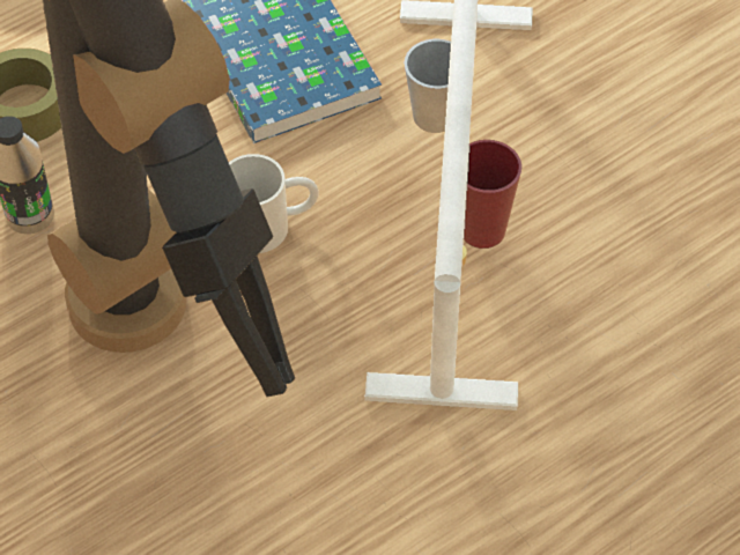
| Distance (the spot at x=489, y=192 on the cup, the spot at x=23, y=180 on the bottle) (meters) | 0.51 |
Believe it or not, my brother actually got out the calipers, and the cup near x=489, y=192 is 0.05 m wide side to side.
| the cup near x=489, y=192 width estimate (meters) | 0.05 |
